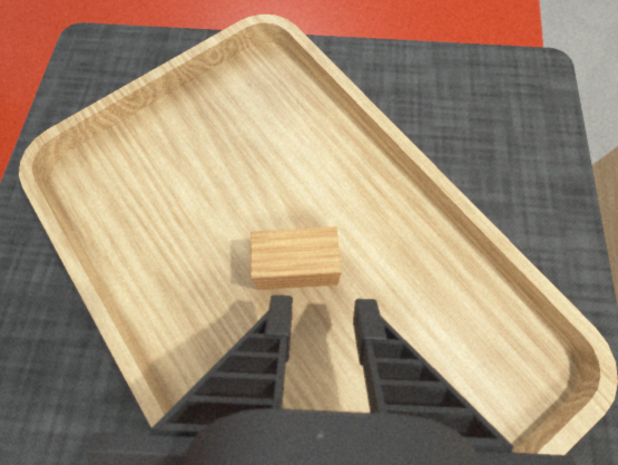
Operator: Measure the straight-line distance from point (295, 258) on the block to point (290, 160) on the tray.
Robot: Roughly 8 cm
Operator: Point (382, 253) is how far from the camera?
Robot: Roughly 23 cm
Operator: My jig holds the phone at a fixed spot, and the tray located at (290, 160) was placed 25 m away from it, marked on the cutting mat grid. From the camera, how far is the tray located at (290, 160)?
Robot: That 25 m doesn't fit this picture. I'd estimate 25 cm.
